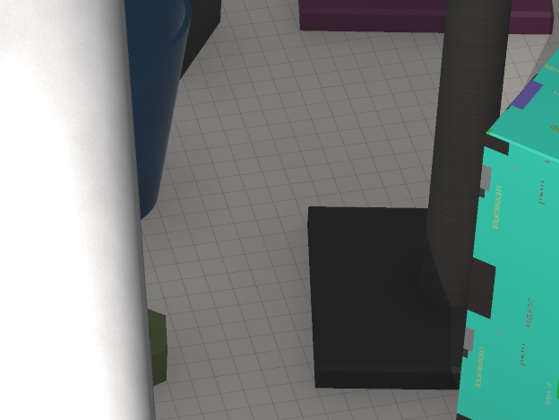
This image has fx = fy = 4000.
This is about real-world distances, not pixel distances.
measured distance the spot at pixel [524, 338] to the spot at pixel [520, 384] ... 3 cm.
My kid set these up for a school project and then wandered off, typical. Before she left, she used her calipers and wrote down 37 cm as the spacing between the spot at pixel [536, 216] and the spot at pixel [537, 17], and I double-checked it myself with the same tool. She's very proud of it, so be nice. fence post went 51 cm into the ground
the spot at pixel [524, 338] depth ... 170 cm.
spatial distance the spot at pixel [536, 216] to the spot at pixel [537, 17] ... 37 cm.
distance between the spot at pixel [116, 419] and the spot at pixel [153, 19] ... 58 cm.
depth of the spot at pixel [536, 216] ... 165 cm.
